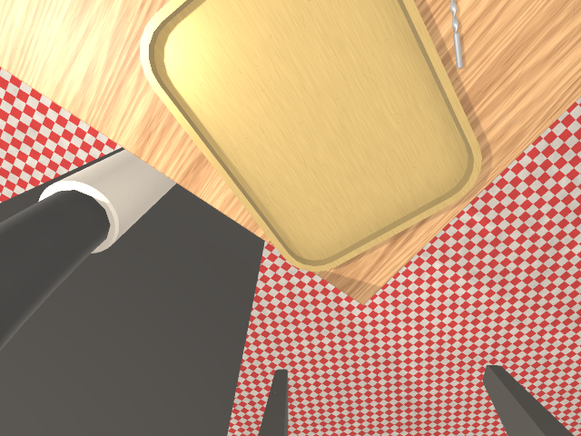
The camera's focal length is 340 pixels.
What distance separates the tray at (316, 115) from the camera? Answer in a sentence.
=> Seen from the camera, the tray at (316, 115) lies at a depth of 348 millimetres.
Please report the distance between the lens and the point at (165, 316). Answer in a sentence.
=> The distance between the lens and the point at (165, 316) is 698 millimetres.
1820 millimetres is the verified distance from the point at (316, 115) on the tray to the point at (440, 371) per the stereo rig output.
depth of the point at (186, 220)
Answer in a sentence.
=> The scene depth at the point at (186, 220) is 1020 millimetres.
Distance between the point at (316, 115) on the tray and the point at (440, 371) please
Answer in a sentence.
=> Measured in 3D, the distance from the point at (316, 115) on the tray to the point at (440, 371) is 1820 millimetres.
